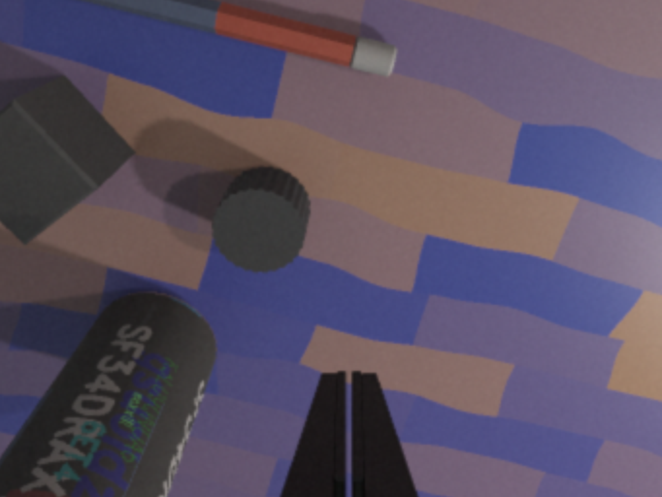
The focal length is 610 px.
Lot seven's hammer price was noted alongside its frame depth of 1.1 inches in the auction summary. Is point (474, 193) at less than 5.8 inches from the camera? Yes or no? No
